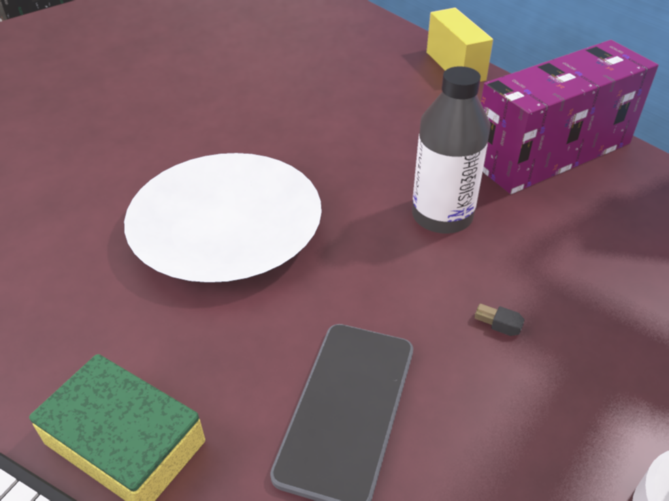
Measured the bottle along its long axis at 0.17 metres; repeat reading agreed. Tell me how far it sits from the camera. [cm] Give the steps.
True size = 17.0 cm (from the question)
Edge pixels: (437, 232), (465, 66)
Apparent size = √((465 - 437)² + (232 - 66)²) = 168 px
Focal length ≈ 670 px
Distance = focal length · true size / apparent size = 670 · 17.0 / 168 = 67.8 cm
